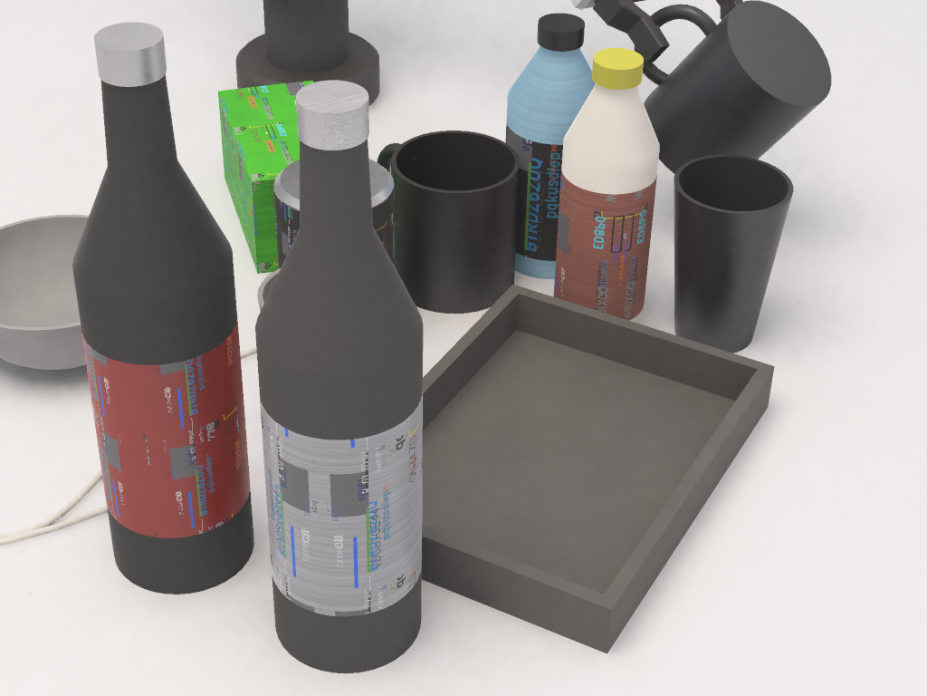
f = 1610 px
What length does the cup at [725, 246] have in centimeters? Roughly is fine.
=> 12
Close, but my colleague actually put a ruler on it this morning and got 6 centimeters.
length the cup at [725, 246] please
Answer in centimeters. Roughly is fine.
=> 6
